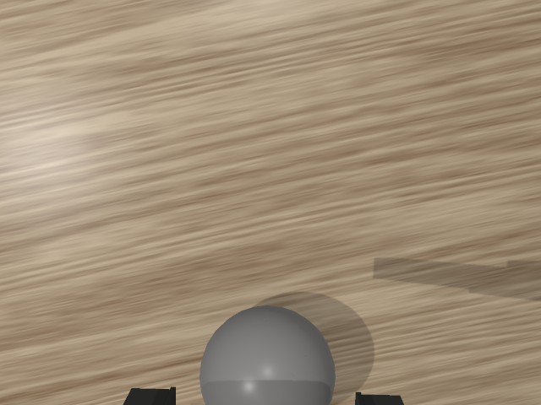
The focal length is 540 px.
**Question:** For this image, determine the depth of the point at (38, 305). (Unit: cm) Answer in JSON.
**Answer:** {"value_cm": 29.6}

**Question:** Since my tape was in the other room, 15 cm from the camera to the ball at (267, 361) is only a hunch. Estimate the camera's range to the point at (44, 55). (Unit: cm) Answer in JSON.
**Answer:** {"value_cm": 27.8}

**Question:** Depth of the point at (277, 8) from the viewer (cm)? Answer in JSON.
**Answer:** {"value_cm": 27.7}

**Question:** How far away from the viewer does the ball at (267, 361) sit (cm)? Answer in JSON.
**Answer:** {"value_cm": 24}

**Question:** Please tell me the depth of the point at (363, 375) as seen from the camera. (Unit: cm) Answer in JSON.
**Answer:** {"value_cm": 30.6}

